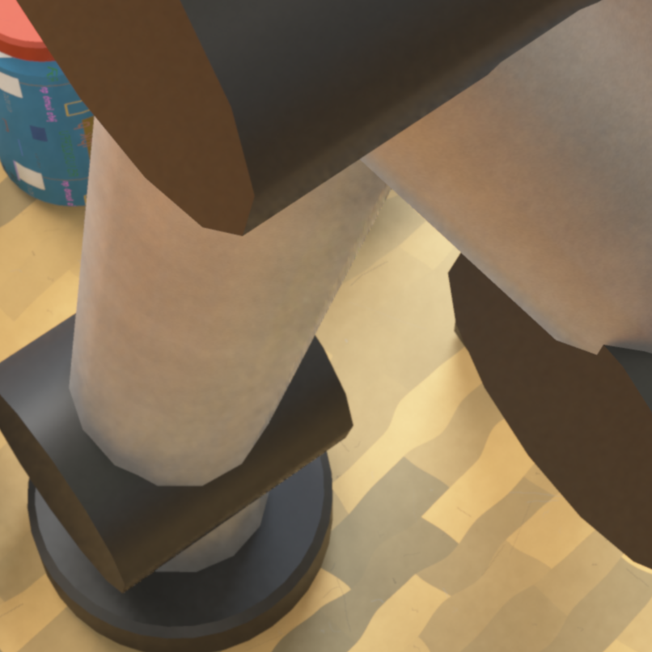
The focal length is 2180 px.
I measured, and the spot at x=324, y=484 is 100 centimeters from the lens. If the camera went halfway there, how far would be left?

That comes to 50 centimeters.

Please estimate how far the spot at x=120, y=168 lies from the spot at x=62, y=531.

I get 47.1 centimeters.

